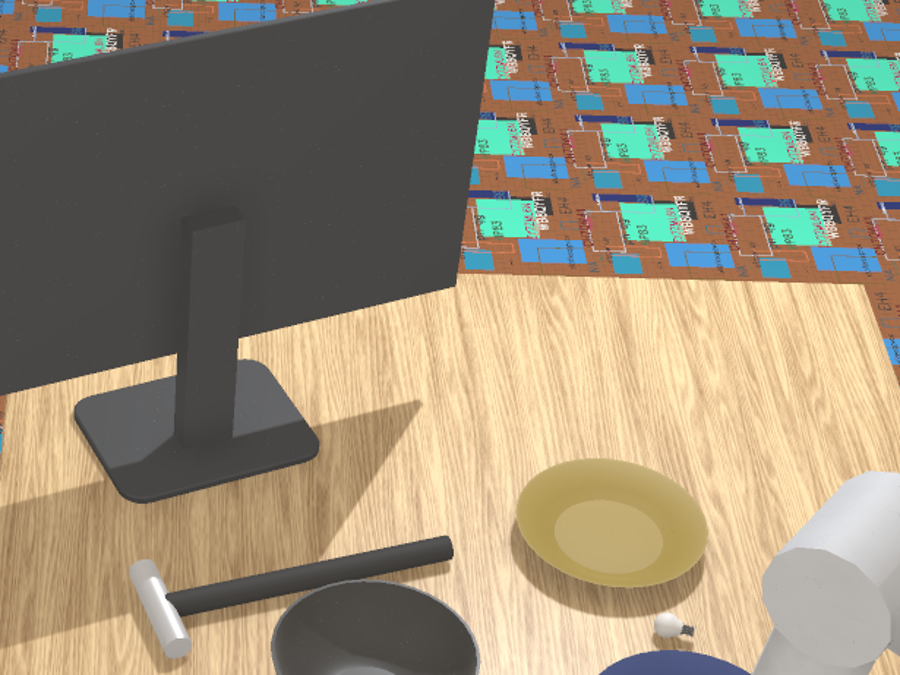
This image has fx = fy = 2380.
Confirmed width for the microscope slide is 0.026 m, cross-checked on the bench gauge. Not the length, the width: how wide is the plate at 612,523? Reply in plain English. The span of the plate at 612,523 from edge to edge is 0.2 m.
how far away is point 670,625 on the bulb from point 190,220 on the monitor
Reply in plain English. A straight line from point 190,220 on the monitor to point 670,625 on the bulb would be 0.6 m long.
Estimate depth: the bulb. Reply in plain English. The depth of the bulb is 2.2 m.
